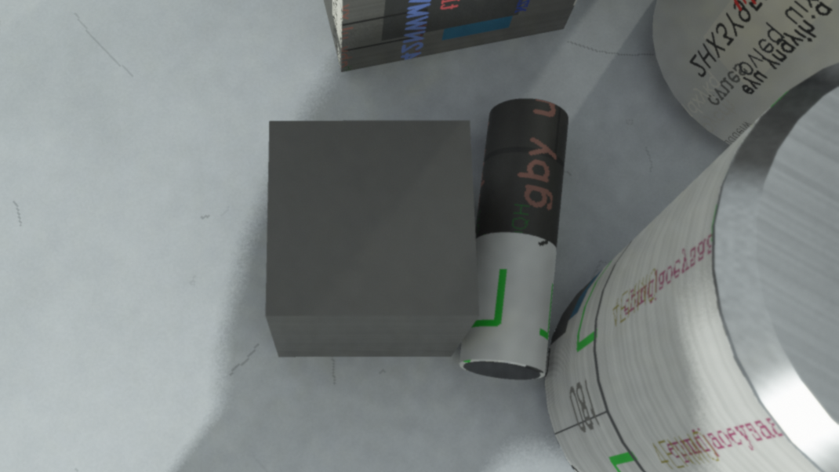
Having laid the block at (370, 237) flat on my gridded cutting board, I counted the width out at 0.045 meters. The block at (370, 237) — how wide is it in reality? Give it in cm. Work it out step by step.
Physical size = 4.5 cm (from the question)
No estimate is needed, so the answer is 4.5 cm.
